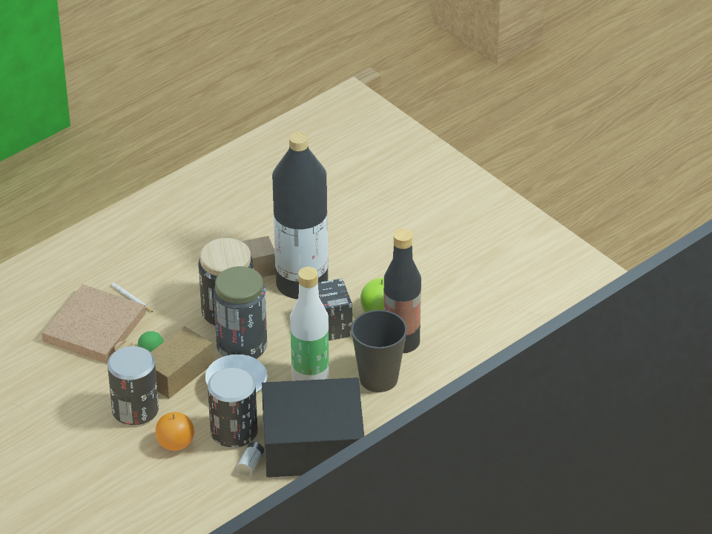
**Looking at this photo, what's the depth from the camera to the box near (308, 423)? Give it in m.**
About 3.7 m from the camera.

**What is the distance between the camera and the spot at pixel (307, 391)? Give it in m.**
It's roughly 3.8 m from the lens.

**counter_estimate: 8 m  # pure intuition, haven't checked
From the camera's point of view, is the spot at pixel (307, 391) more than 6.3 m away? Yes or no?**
No.

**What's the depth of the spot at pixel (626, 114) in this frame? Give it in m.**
Somewhere near 5.8 m.

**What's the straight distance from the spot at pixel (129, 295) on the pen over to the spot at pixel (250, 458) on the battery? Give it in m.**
Just about 0.4 m.

